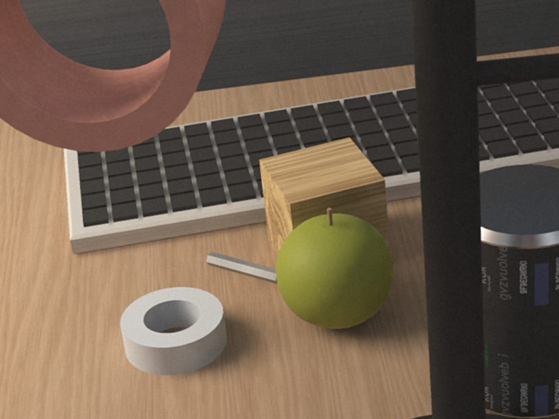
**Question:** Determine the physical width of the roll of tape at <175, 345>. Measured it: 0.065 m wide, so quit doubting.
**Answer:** 0.065 m

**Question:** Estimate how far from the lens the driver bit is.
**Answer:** About 0.978 m

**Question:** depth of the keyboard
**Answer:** About 1.095 m

